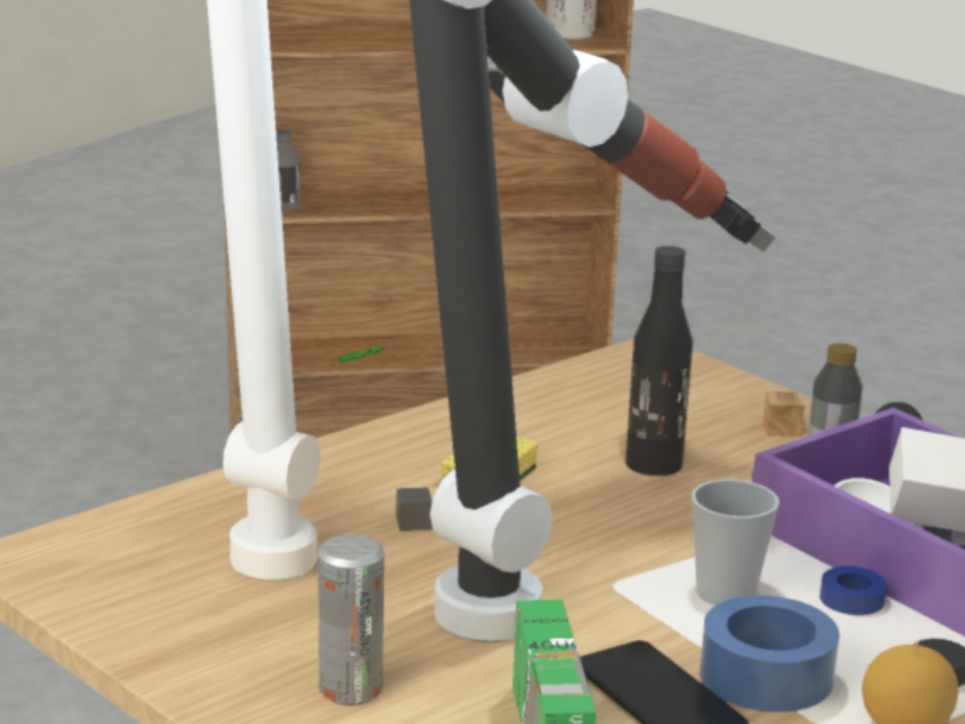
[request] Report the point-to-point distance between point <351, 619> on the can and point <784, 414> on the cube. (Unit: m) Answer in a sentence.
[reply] A string stretched from point <351, 619> on the can to point <784, 414> on the cube would measure 0.72 m.
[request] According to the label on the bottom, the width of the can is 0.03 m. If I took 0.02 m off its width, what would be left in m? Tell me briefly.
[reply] That comes to 0.01 m.
